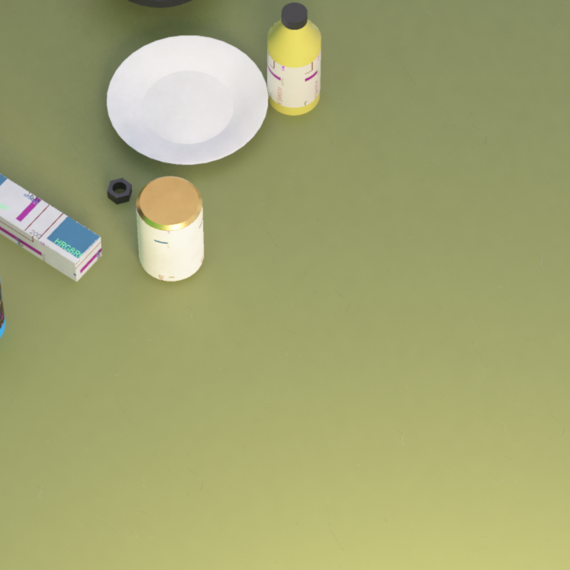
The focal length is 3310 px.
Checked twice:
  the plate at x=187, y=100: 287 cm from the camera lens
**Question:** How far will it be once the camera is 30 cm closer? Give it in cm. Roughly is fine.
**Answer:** 257

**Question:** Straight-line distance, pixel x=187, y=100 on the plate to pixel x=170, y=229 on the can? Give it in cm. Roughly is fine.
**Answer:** 20

